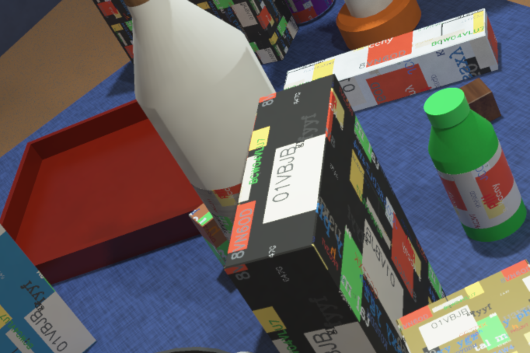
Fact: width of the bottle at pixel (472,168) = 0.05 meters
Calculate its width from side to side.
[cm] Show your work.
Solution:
Actual size = 5.0 cm (as stated)
There's nothing to calculate: the width is 5.0 cm.
